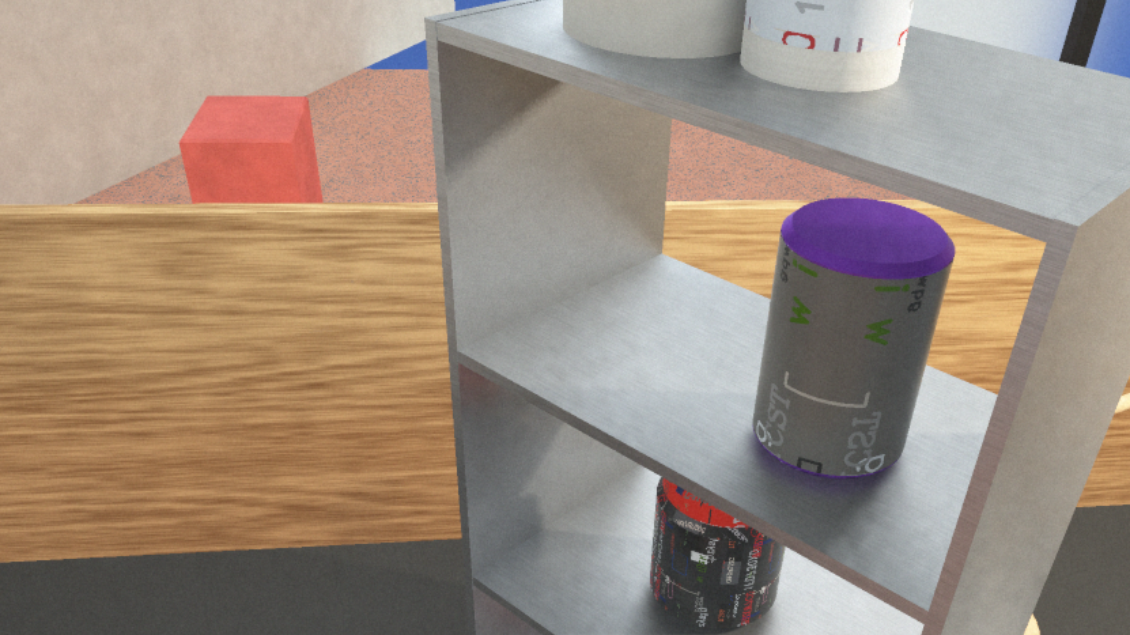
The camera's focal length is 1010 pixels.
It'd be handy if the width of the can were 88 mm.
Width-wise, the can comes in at 71 mm.
